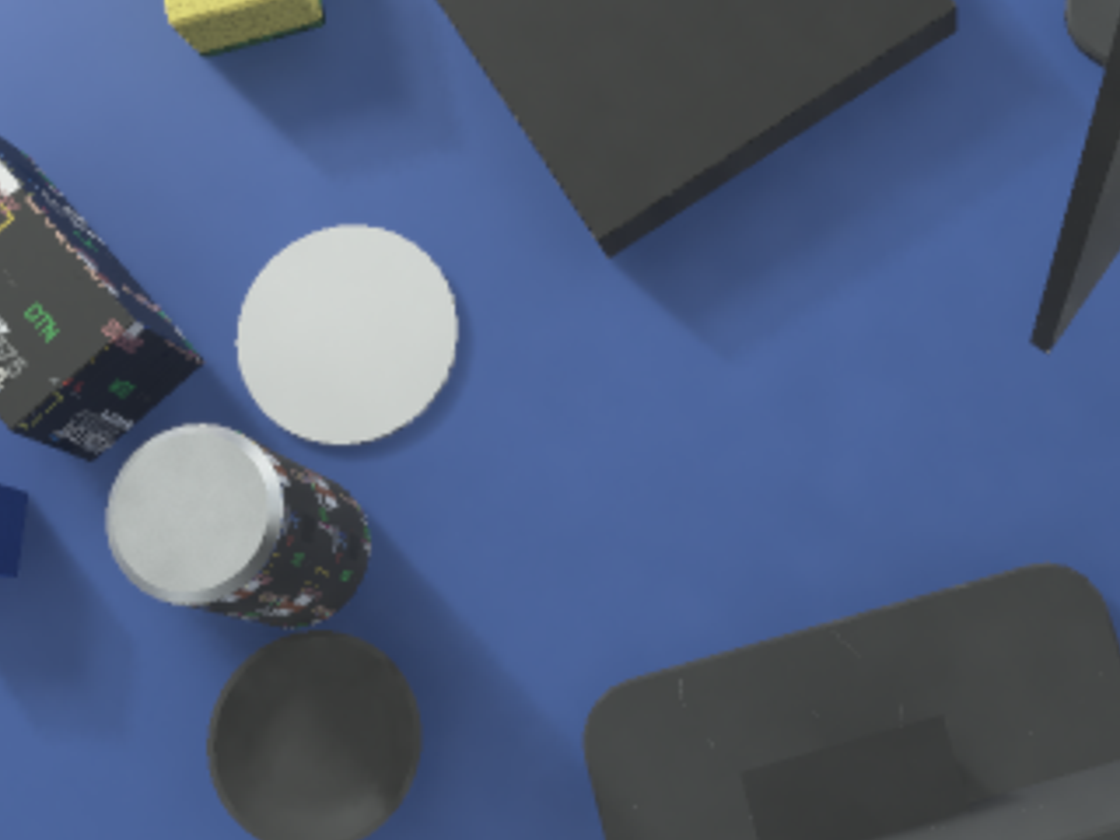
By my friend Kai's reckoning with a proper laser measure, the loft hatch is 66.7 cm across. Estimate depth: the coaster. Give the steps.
True span ≈ 9.5 cm
Opposite edges: (239, 334), (456, 334)
Span in the image = 456 − 239 = 217 px
Focal length ≈ 1900 px
Depth = focal length × true span ÷ span in the image = 1900 × 9.5 ÷ 217 = 83.2 cm
